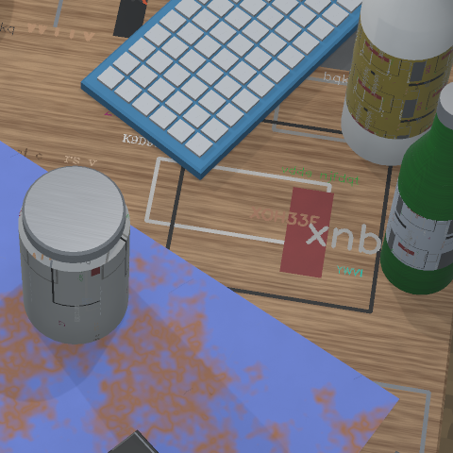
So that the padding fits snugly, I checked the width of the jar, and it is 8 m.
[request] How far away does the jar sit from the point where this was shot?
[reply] 151 centimeters
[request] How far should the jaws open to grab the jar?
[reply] About 8 centimeters, going by the photo. Is 8 m a typo?
